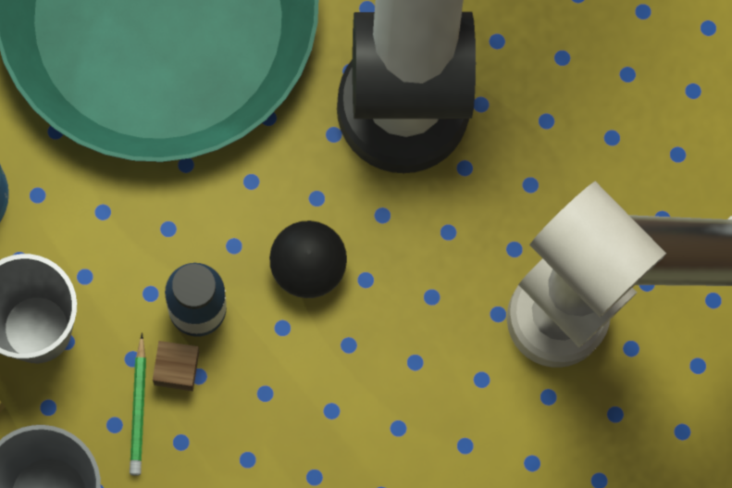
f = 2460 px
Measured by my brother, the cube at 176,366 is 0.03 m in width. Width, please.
No need to estimate: it's 0.03 m.
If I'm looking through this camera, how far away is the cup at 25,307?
The camera is 1.84 m from the cup at 25,307.
